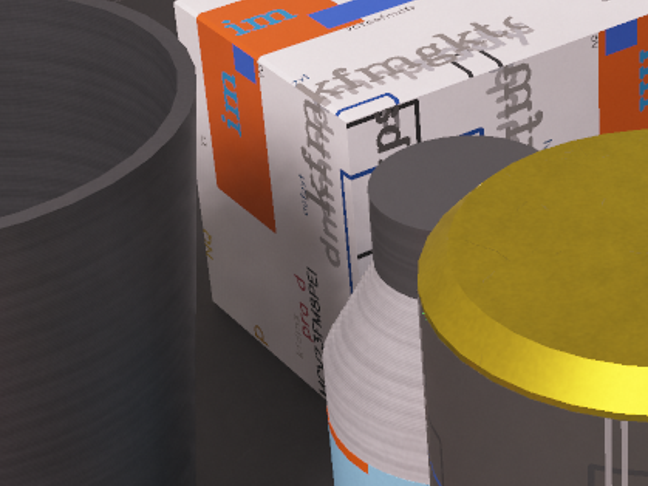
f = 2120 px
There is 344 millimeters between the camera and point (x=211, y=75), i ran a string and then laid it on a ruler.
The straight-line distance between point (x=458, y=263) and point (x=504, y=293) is 7 millimeters.
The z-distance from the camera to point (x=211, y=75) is 344 millimeters.
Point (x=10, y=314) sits 241 millimeters from the camera.
